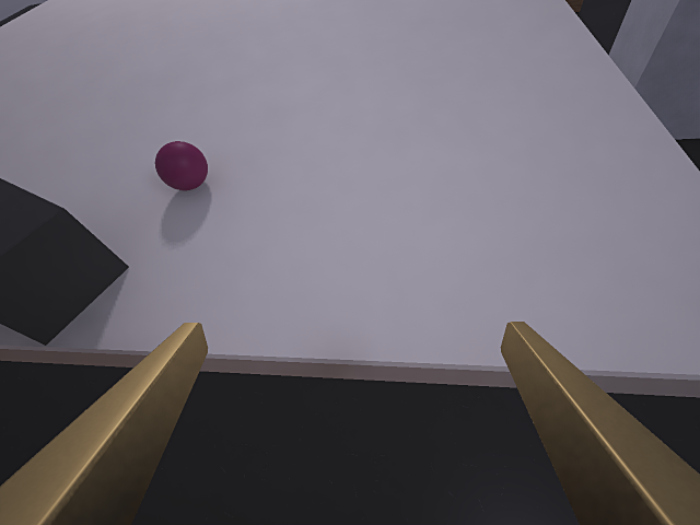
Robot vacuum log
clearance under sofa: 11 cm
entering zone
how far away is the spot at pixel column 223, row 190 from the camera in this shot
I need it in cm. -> approx. 31.3 cm
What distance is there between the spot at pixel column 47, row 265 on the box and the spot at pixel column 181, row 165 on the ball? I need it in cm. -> approx. 12 cm
